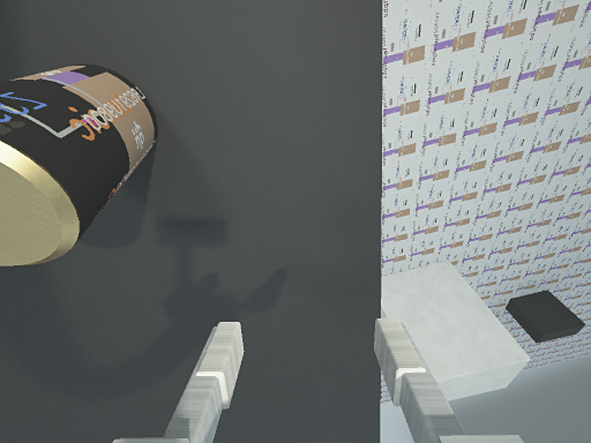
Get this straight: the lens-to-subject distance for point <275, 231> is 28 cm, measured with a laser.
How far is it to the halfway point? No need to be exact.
14 cm
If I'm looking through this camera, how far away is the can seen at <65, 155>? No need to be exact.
approximately 10 cm
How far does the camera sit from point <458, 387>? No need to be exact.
approximately 143 cm
